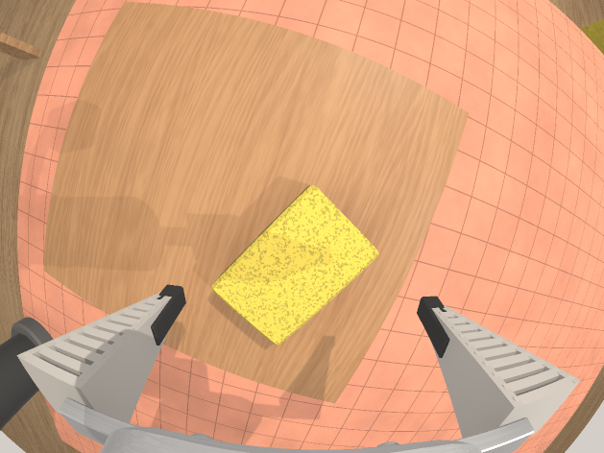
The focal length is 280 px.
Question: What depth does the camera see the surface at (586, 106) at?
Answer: 171 mm

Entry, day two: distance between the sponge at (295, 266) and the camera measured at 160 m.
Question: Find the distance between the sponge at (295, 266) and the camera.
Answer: Roughly 164 mm. The 160 m figure must have the wrong number or unit.

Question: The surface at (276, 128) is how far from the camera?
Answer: 177 mm

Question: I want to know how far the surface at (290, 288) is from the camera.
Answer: 166 mm

